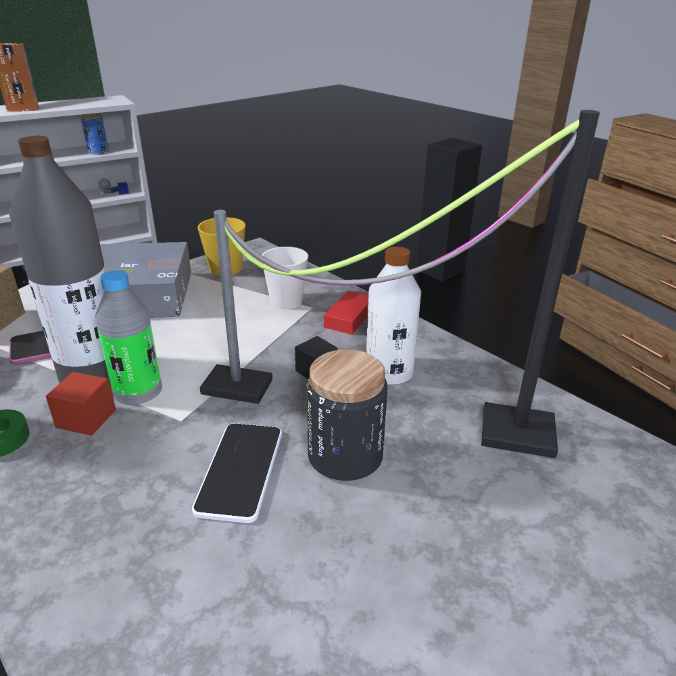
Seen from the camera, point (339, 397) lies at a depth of 59 centimetres.
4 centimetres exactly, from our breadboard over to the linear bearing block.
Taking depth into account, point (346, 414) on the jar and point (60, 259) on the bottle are 37 centimetres apart.
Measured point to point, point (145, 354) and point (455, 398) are 40 centimetres apart.
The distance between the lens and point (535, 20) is 277 centimetres.
